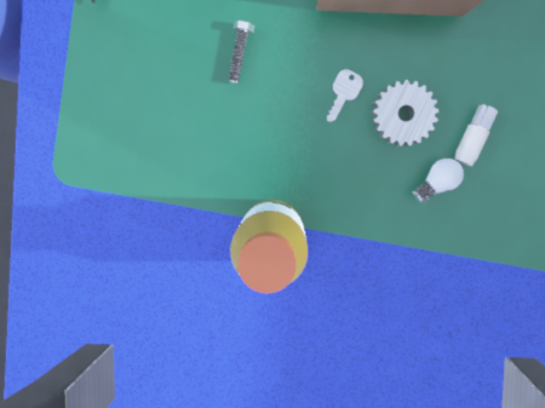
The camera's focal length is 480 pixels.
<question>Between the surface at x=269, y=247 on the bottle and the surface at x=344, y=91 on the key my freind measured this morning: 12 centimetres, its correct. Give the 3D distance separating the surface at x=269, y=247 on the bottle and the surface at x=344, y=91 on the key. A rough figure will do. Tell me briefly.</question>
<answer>Using the given value, 12 centimetres.</answer>
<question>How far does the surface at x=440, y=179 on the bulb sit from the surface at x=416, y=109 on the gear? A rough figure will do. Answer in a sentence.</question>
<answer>It comes to 4 centimetres.</answer>
